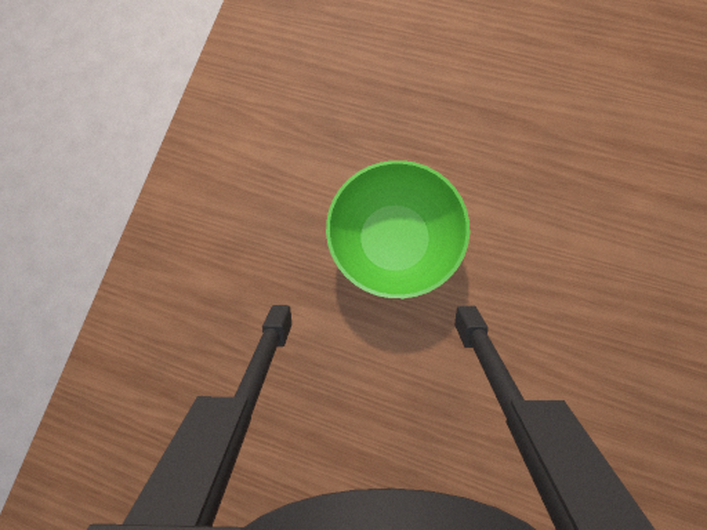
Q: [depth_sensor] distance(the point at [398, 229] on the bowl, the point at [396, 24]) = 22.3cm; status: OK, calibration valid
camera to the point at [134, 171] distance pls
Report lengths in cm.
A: About 108cm.
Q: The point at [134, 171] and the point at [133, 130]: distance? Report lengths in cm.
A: About 15.1cm.
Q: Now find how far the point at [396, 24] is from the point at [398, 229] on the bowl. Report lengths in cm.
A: 22.3cm.
